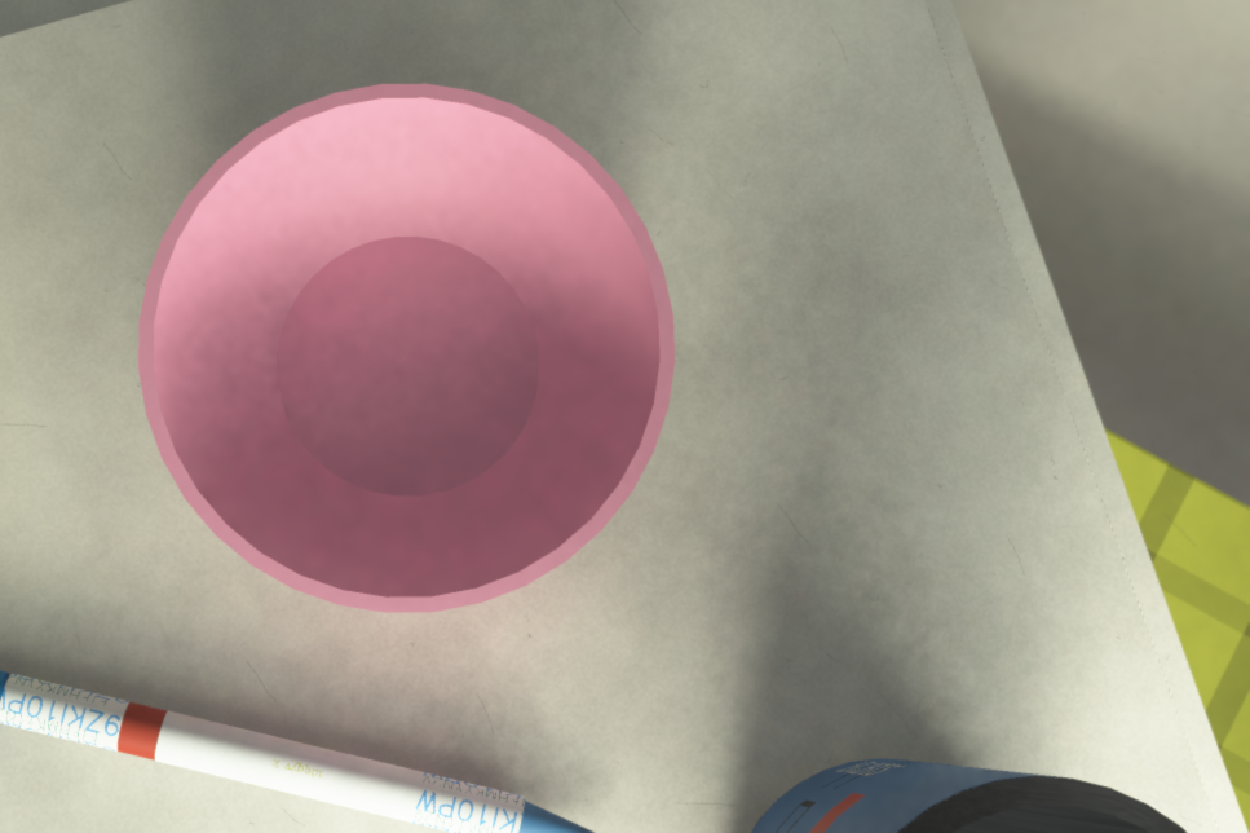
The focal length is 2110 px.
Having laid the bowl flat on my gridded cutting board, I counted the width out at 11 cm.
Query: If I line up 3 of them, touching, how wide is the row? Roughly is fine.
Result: 33 cm
